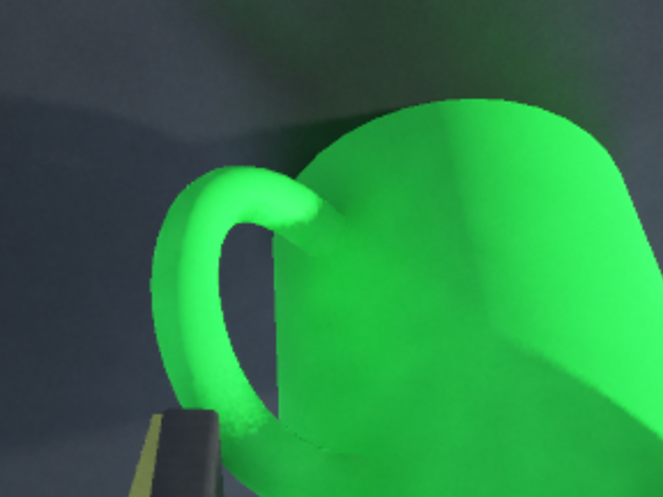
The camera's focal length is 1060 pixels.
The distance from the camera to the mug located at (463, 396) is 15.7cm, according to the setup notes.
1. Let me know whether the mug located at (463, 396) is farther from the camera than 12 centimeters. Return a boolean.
True
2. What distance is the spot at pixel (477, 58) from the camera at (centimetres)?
It's 19.9 centimeters away.
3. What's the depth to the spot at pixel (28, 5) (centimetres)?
18.4 centimeters.
